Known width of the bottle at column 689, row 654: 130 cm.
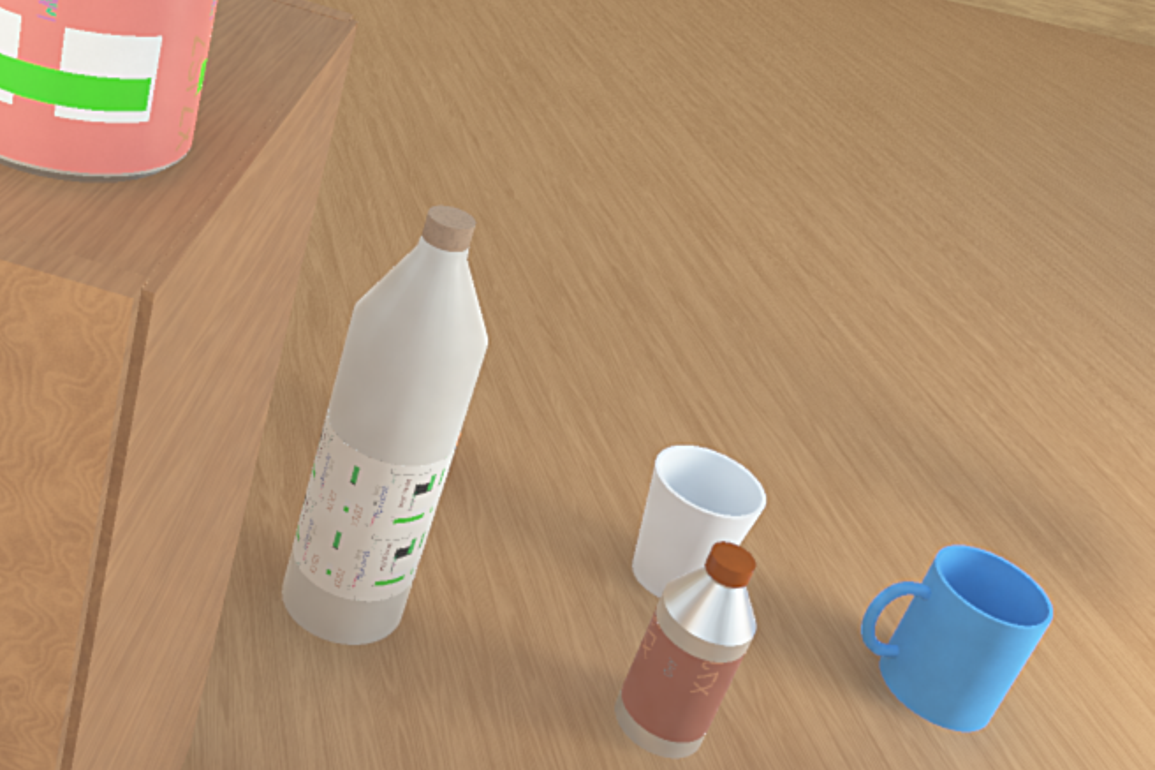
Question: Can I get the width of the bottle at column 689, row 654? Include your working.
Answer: 130 cm can't be right, so I'll go by the picture.
Depth ≈ 83.9 cm
Edge pixels: (648, 627), (737, 669)
Span in the image = √((737 - 648)² + (669 - 627)²) = 98 px
Focal length ≈ 1280 px
True span = depth · span in the image / focal length = 83.9 · 98 / 1280 = 6.4 cm
